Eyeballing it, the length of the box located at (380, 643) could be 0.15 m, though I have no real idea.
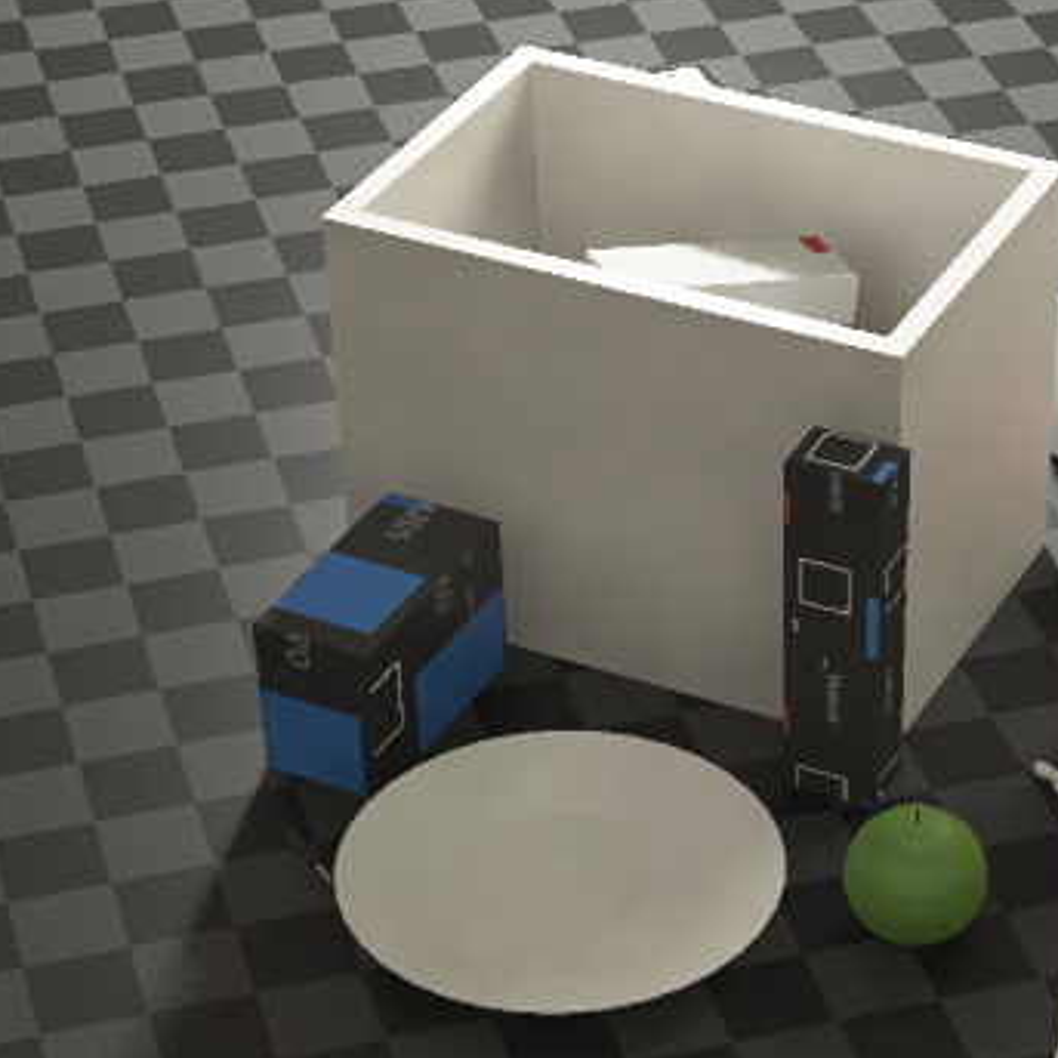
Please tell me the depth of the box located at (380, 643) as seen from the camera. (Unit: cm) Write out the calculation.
True span ≈ 15.9 cm
Edges: (265, 761), (498, 528)
Apparent span = √((498 - 265)² + (761 - 528)²) = 330 px
Focal length ≈ 3660 px
Distance = focal length · true span / apparent span = 3660 · 15.9 / 330 = 176.3 cm
